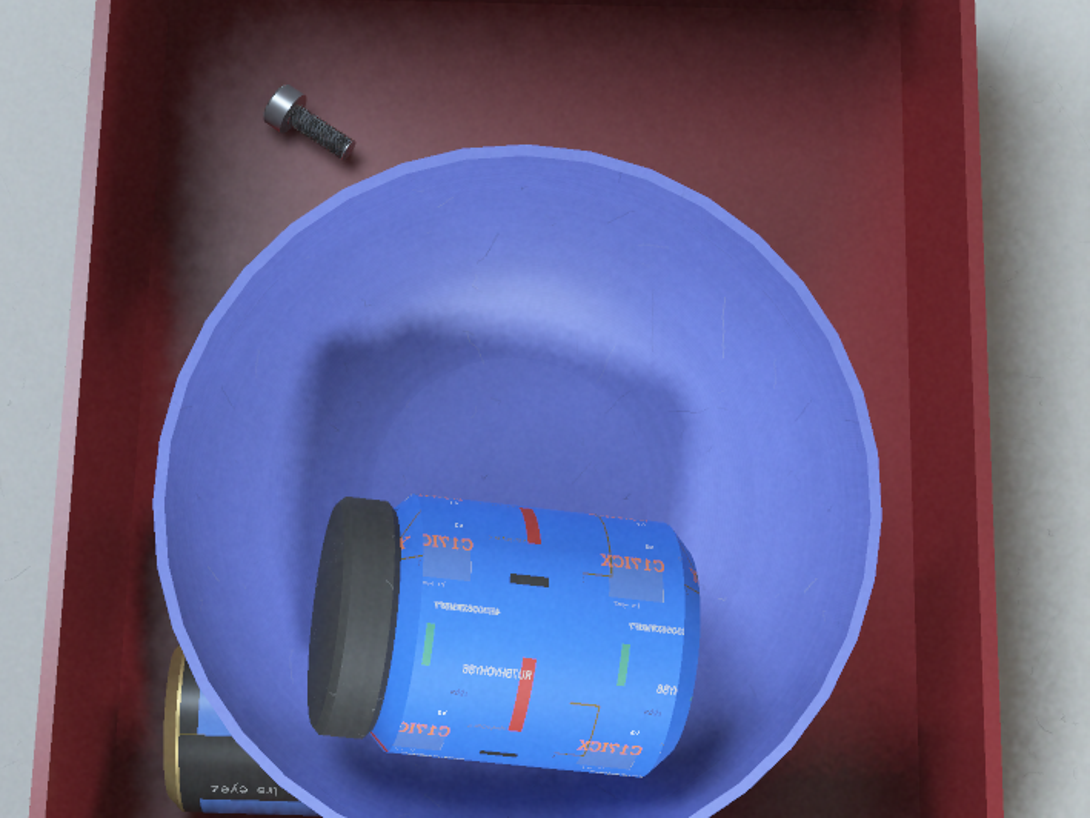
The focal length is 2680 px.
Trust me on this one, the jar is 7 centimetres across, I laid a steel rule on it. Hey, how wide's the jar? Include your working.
True size ≈ 7.0 cm (from the question)
So the width is 7.0 cm.
